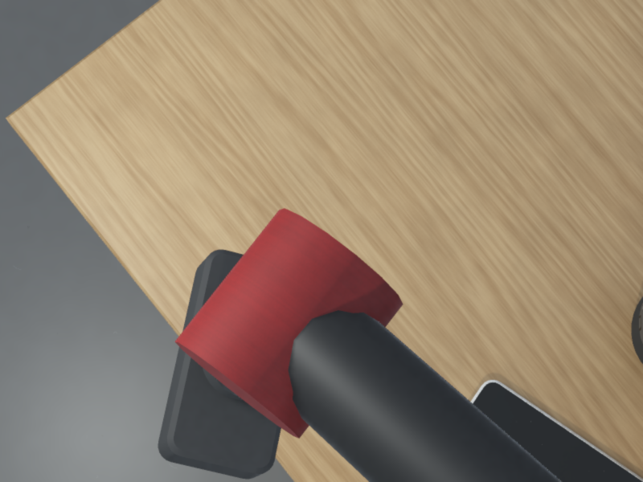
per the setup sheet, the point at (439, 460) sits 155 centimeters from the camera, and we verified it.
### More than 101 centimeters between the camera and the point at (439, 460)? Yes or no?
yes

